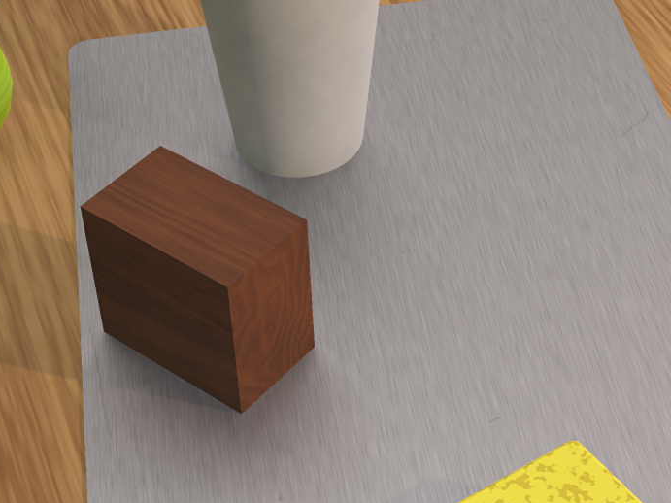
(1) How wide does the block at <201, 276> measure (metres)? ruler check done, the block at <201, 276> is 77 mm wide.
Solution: 0.077m
